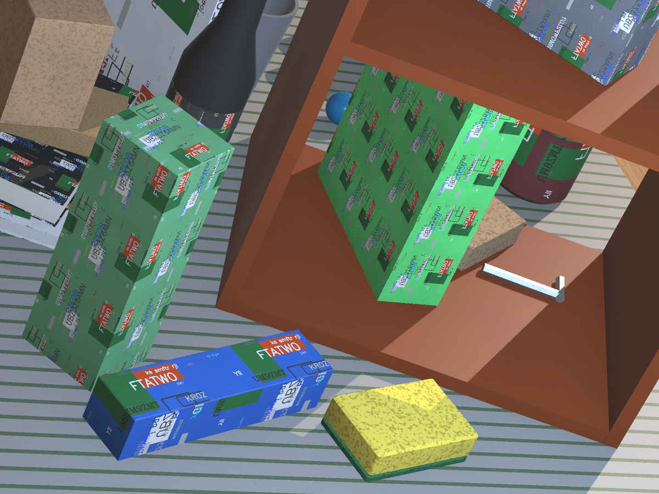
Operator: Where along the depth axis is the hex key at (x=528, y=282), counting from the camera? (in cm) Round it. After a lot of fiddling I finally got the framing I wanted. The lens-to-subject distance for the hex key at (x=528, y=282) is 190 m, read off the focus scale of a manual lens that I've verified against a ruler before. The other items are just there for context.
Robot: About 186 cm, going by the photo. Is 190 m a typo?
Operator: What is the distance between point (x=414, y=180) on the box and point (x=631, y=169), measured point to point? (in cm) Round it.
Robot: Around 202 cm
